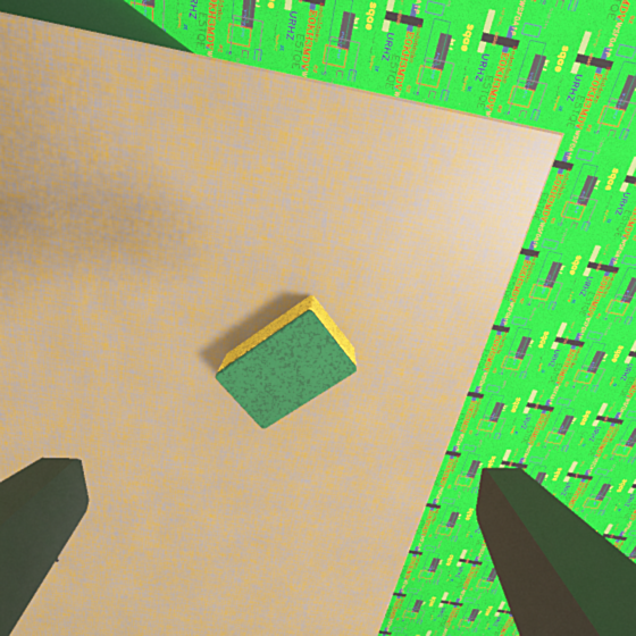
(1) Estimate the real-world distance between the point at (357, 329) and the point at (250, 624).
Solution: 36.8 cm
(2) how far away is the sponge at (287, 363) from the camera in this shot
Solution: 30.6 cm
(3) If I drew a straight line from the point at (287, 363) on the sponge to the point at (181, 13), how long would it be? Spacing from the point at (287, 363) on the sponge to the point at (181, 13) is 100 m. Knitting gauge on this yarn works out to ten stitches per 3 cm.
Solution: About 103 cm, going by the photo. Is 100 m a typo?
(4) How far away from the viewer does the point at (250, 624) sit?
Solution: 46.6 cm
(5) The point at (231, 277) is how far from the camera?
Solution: 32.4 cm
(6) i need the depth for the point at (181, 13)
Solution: 96.9 cm
